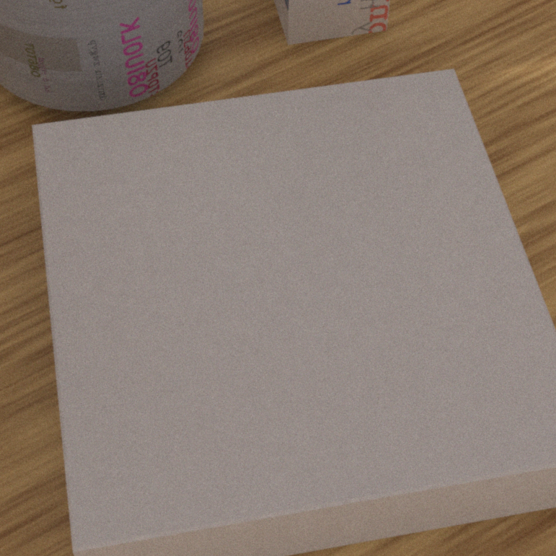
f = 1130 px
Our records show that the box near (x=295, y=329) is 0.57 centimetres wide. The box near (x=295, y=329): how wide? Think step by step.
0.57 centimetres can't be right, so I'll go by the picture.
Depth ≈ 30.1 cm
Opposite edges: (55, 359), (533, 273)
Apparent size = √((533 - 55)² + (359 - 273)²) = 486 px
Actual size = depth · apparent size / focal length = 30.1 · 486 / 1130 = 12.9 cm
